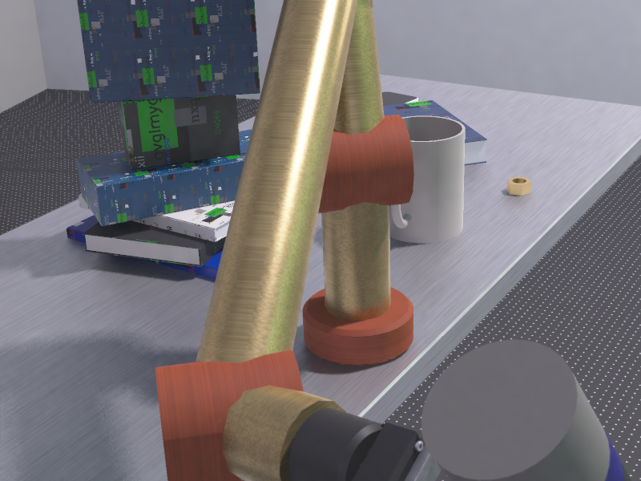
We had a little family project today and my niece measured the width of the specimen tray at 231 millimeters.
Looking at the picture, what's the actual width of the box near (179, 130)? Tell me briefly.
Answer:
Roughly 68 millimeters.
